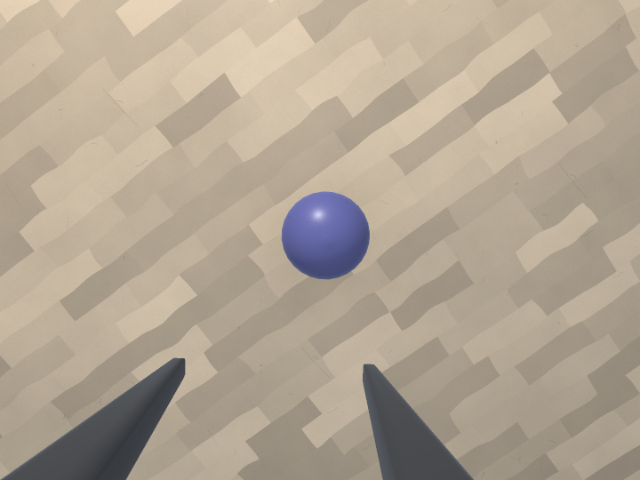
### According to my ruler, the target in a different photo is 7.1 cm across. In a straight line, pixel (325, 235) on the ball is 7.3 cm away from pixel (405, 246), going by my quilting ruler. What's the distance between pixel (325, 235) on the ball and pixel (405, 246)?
7.3 cm

